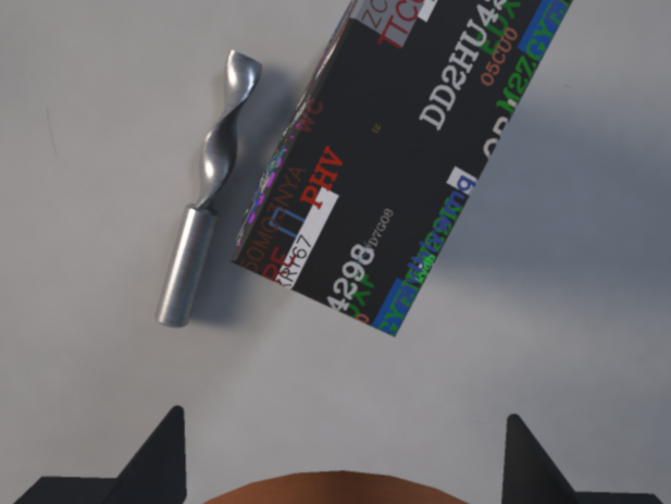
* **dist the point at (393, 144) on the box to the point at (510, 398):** 6 inches
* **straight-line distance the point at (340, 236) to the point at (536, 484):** 2.3 inches
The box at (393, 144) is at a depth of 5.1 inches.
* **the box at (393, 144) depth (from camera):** 5.1 inches
